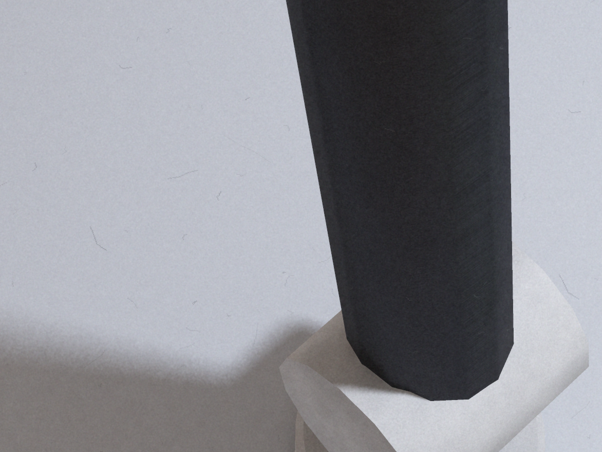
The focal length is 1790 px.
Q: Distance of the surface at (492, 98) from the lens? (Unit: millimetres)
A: About 599mm
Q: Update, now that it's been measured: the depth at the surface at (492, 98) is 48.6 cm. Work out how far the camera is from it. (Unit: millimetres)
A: 486mm
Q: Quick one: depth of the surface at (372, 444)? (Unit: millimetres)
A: About 622mm
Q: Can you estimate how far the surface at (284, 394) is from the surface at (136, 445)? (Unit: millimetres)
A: About 65mm
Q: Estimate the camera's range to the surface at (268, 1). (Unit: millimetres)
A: About 836mm
